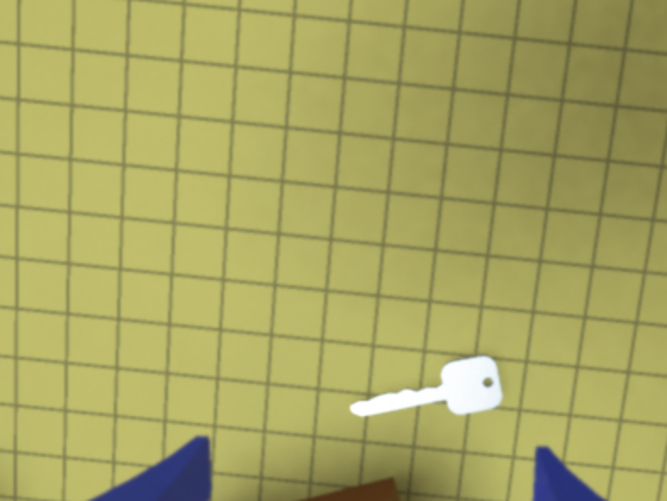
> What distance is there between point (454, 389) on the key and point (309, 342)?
54 mm.
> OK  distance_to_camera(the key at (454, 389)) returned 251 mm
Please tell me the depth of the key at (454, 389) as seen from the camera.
251 mm.
